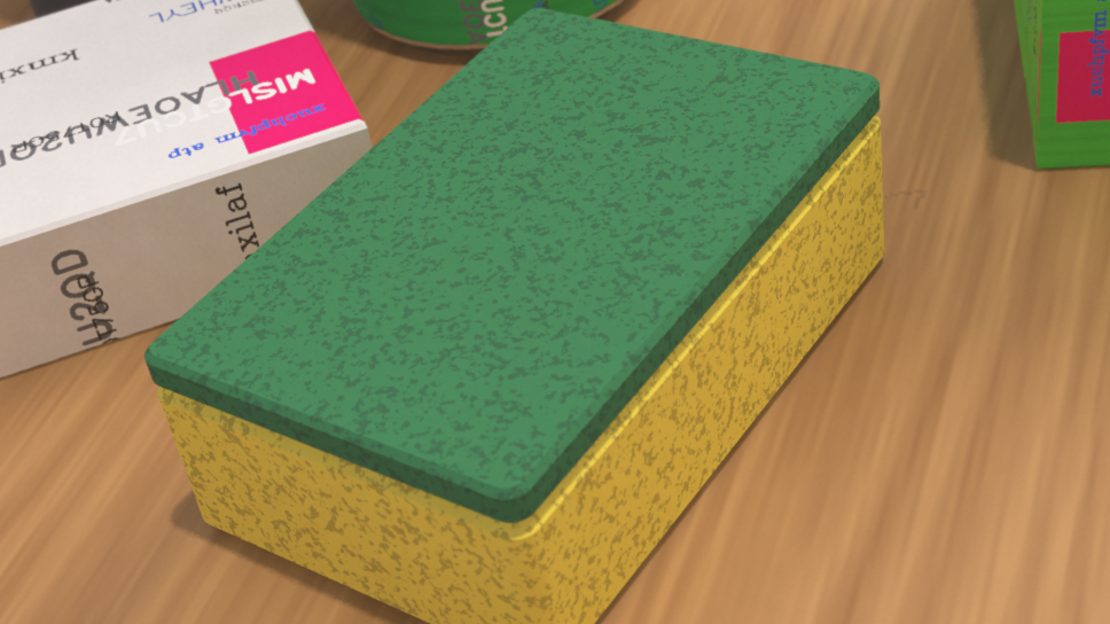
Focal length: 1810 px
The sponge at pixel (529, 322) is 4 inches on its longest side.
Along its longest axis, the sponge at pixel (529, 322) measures 4 inches.
